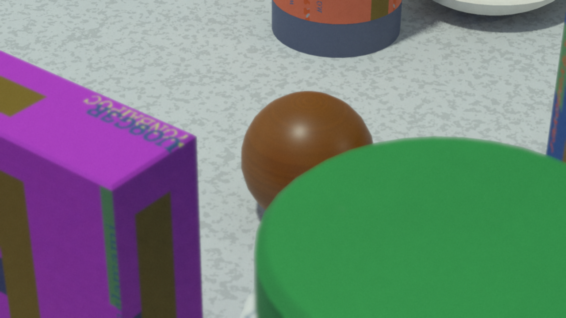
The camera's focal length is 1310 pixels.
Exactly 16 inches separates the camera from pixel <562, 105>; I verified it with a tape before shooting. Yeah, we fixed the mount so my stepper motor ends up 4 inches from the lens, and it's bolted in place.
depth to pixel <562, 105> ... 16 inches.
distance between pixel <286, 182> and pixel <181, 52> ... 7 inches.
